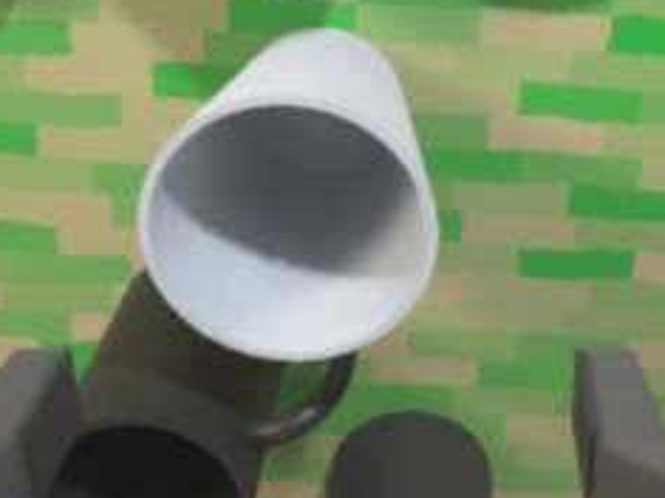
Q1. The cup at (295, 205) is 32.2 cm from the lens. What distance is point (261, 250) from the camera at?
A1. around 30 cm

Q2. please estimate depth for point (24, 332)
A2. around 38 cm

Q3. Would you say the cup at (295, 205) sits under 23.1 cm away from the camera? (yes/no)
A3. no

